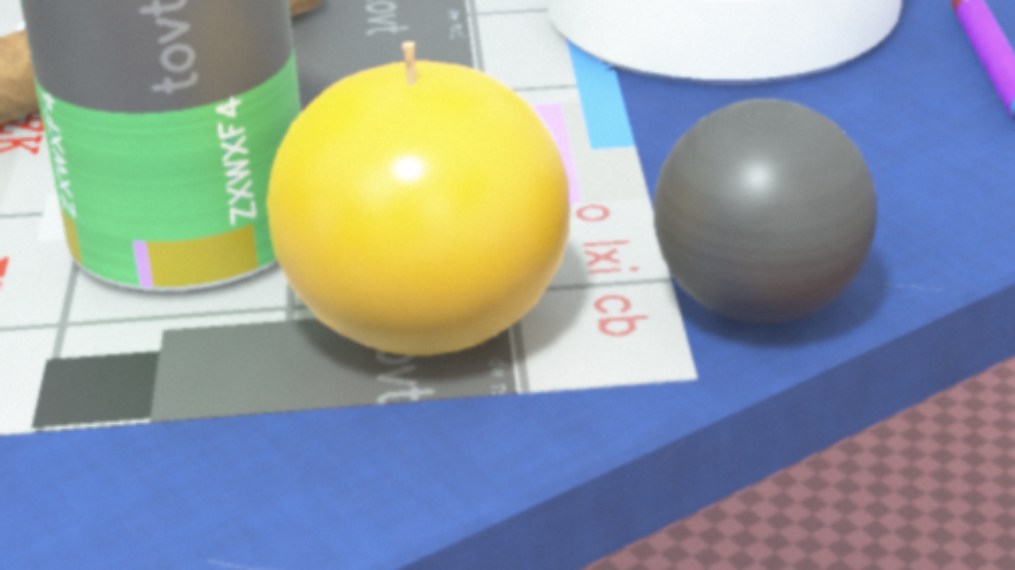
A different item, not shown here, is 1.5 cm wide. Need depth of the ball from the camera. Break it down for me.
True span ≈ 5.5 cm
Edges: (654, 211), (876, 211)
Span in the image = 876 - 654 = 222 px
Focal length ≈ 1920 px
Distance from the camera = focal length · true span / span in the image = 1920 · 5.5 / 222 = 47.6 cm
